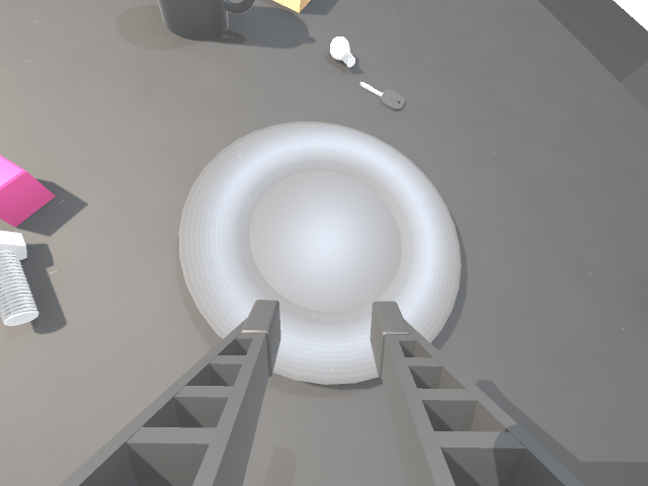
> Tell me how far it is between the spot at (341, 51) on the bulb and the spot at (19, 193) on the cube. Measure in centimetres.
About 33 cm, straight-line.
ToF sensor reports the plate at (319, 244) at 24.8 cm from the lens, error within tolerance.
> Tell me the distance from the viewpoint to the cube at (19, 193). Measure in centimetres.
That's 20 cm.
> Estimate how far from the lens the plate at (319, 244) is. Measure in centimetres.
24.8 cm, going by the figure you gave.
